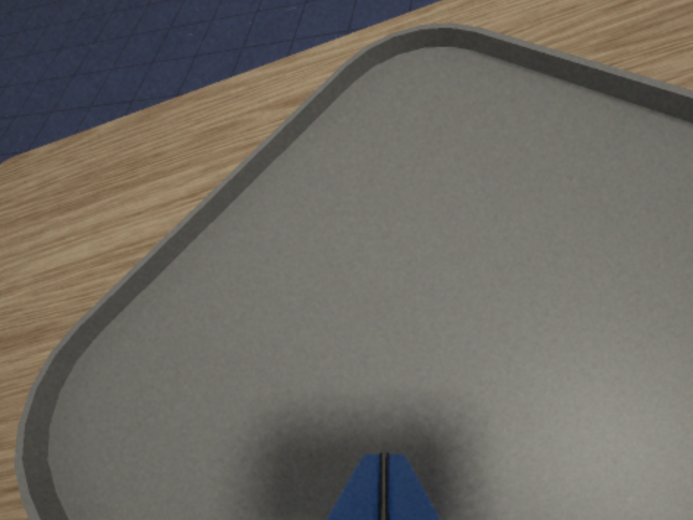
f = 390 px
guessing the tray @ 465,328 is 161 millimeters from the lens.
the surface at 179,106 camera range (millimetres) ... 263
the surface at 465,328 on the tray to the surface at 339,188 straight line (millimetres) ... 89
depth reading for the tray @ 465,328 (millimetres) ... 133
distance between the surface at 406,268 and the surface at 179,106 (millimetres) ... 194
